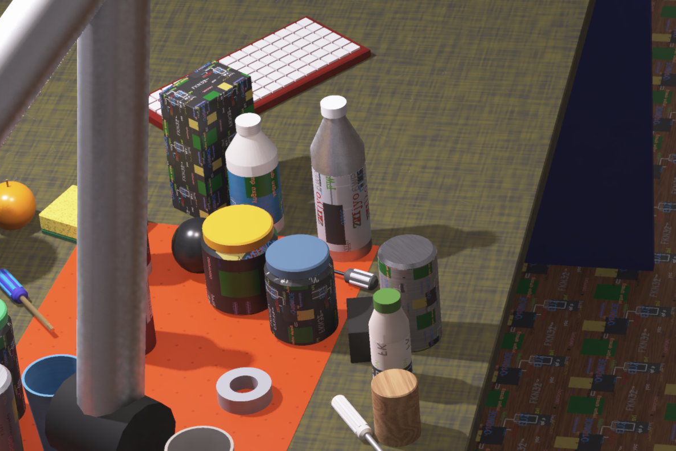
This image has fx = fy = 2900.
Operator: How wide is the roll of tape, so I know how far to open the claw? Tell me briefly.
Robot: The roll of tape: about 0.06m.
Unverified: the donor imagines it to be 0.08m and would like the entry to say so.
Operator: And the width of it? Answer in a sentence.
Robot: That'd be about 0.06m.
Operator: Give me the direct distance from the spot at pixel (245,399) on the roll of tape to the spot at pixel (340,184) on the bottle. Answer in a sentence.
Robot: It comes to 0.31m.
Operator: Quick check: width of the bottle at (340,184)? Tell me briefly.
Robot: Roughly 0.06m.
